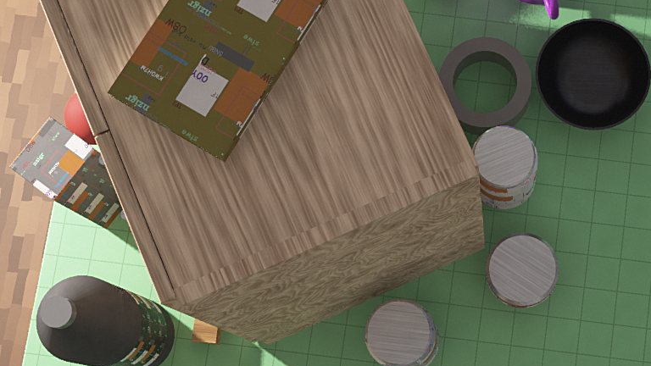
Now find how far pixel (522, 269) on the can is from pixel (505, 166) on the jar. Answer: Approx. 15 centimeters
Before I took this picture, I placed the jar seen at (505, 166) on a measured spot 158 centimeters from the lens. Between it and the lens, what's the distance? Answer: 158 centimeters
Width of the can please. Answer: Approx. 8 centimeters
